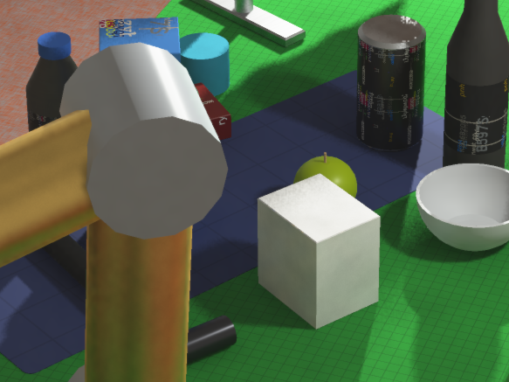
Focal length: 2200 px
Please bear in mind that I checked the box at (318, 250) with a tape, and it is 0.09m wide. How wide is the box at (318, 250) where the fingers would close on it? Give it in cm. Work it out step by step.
Physical size: about 9.0 cm (from the question)
No estimate is needed, so the answer is 9.0 cm.
